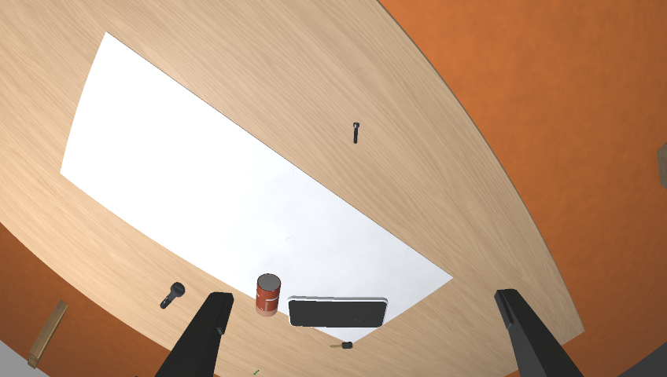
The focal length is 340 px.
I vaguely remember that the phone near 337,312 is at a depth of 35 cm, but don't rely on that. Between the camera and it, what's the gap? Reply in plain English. 49 cm or so.
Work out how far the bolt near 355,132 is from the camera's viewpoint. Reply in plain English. Its depth is about 34 cm.
